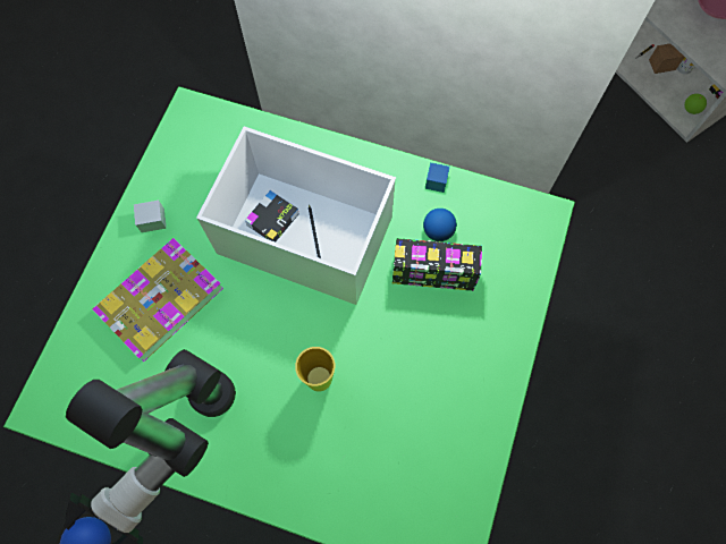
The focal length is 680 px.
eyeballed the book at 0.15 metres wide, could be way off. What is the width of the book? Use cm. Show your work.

Distance ≈ 128.5 cm
Edge pixels: (118, 335), (197, 262)
Apparent span = √((197 - 118)² + (335 - 262)²) = 108 px
True span = distance × apparent span / focal length = 128.5 × 108 / 680 = 20.4 cm
